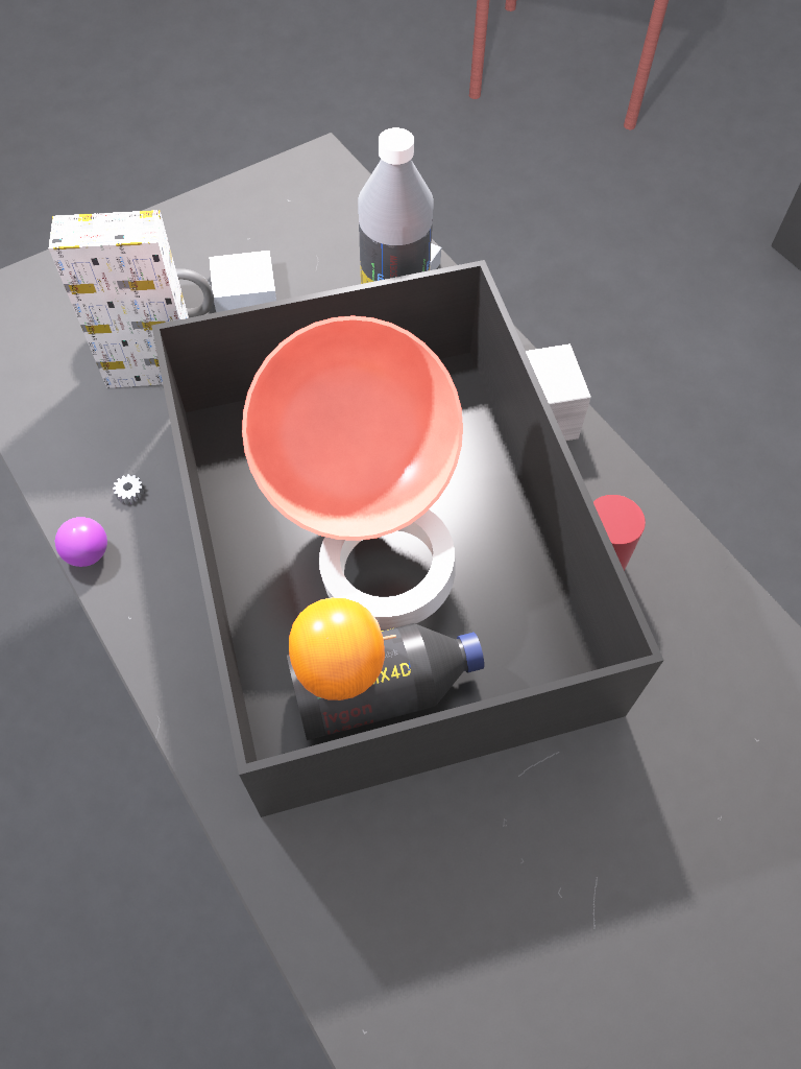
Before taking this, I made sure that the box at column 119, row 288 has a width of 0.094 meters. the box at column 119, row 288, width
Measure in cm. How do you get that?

Physical size: about 9.4 cm (from the question)
There's nothing to calculate: the width is 9.4 cm.
